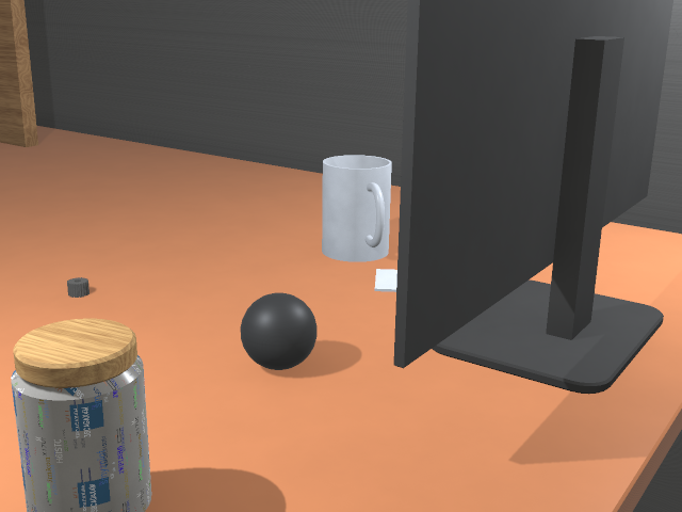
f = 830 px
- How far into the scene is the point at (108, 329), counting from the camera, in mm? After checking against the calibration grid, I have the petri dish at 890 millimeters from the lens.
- around 507 millimeters
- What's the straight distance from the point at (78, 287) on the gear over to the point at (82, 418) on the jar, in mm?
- around 435 millimeters
